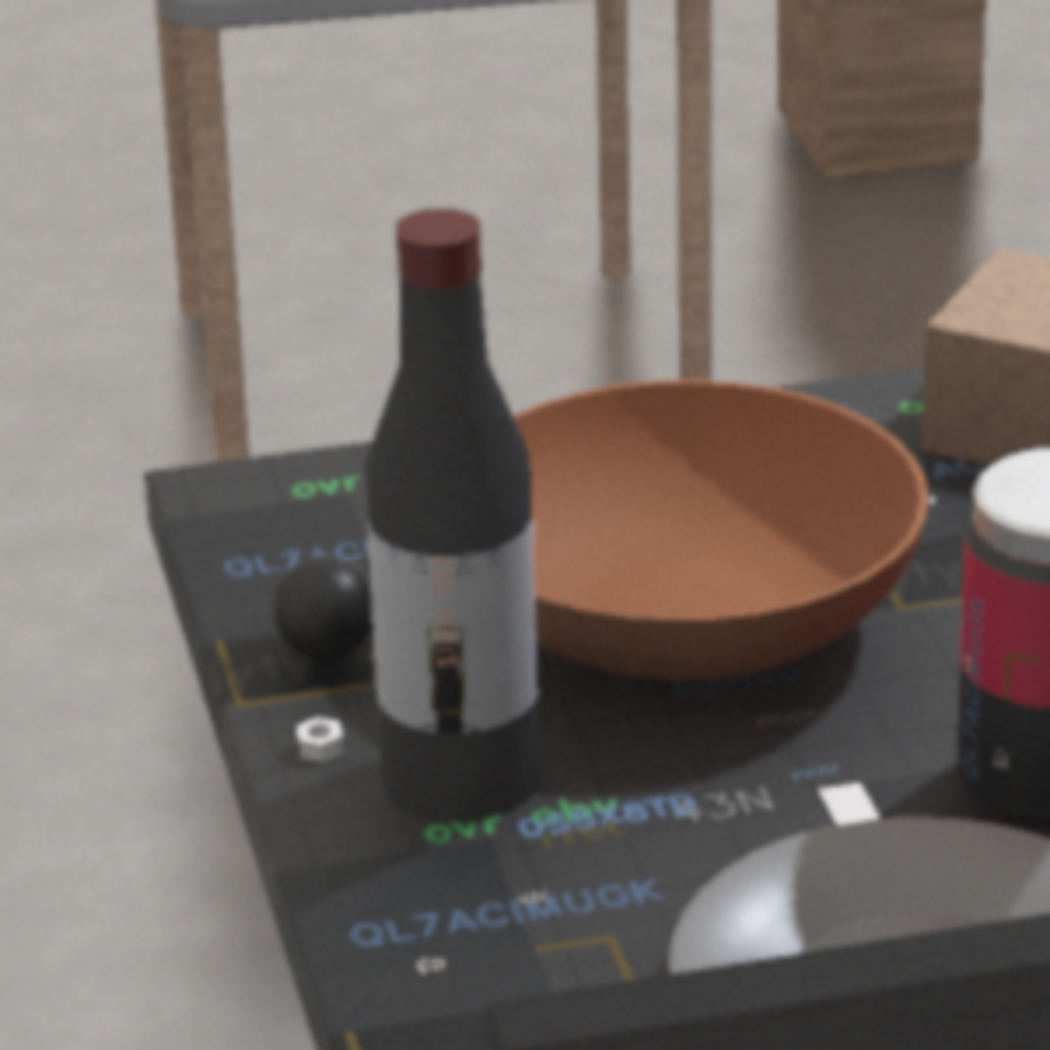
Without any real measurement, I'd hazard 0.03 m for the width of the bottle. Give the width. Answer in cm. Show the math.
Depth ≈ 147.2 cm
Endpoints: (370, 517), (531, 511)
Apparent size = √((531 - 370)² + (517 - 511)²) = 161 px
Focal length ≈ 4090 px
Real size = depth · apparent size / focal length = 147.2 · 161 / 4090 = 5.8 cm
